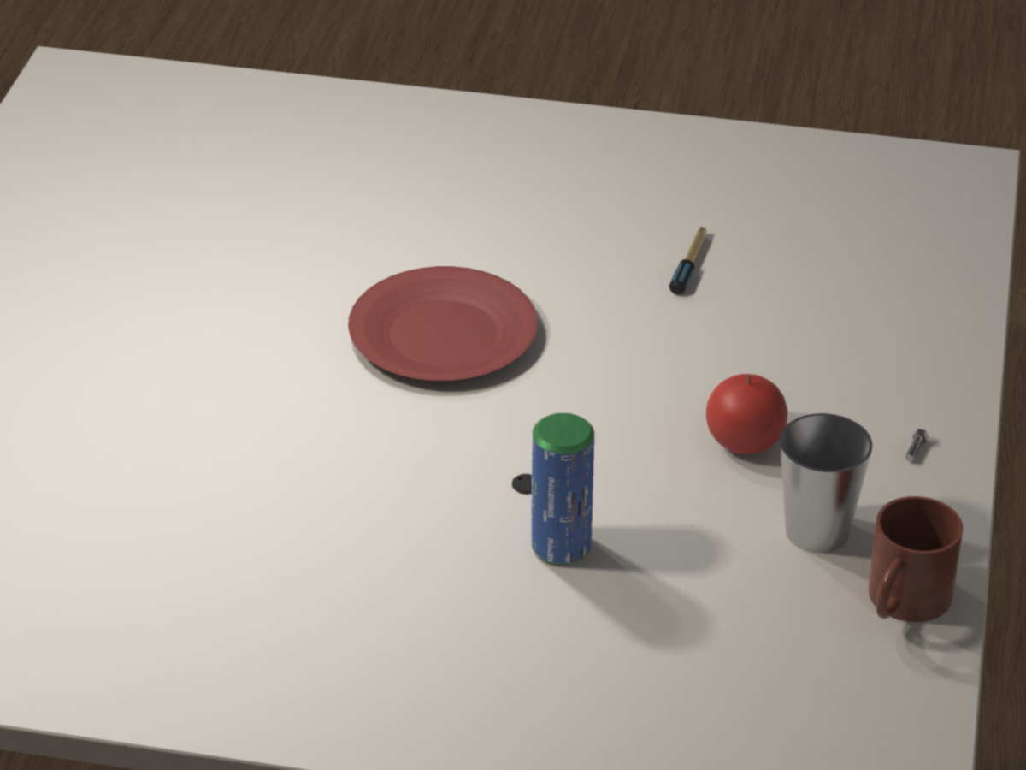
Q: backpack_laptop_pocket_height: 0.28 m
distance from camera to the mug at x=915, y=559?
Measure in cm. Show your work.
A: Real span ≈ 10.7 cm
Endpoints: (907, 621), (922, 497)
Apparent span = √((922 − 907)² + (621 − 497)²) = 125 px
Focal length ≈ 2600 px
Depth = focal length × real span ÷ apparent span = 2600 × 10.7 ÷ 125 = 222.6 cm
